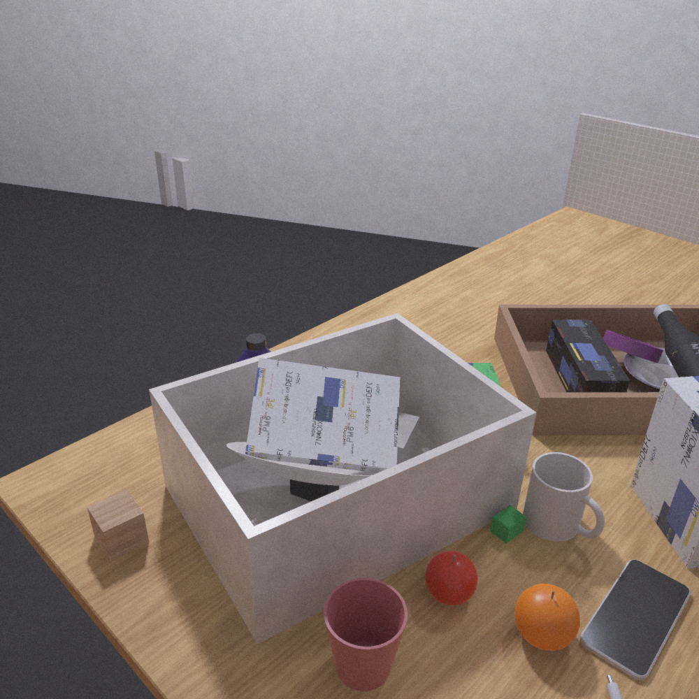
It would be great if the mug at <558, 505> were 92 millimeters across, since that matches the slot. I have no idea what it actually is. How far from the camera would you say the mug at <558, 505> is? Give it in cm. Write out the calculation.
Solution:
True size ≈ 8.2 cm
Edges: (525, 500), (589, 493)
Size in the image = √((589 - 525)² + (500 - 493)²) = 64 px
Focal length ≈ 690 px
Distance = focal length × true size / size in the image = 690 × 8.2 / 64 = 88.4 cm
